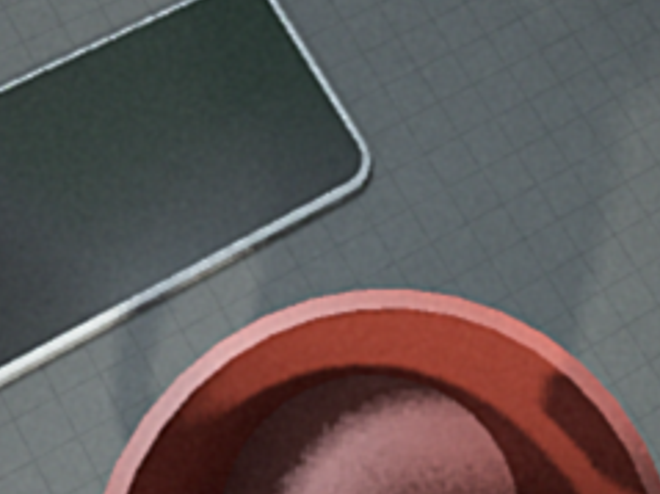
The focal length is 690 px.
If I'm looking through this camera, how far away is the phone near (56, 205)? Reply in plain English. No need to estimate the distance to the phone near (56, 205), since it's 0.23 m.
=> 0.23 m from the camera.
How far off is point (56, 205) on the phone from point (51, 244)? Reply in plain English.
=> It comes to 0.013 m.
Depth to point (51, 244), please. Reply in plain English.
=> Depth: 0.226 m.
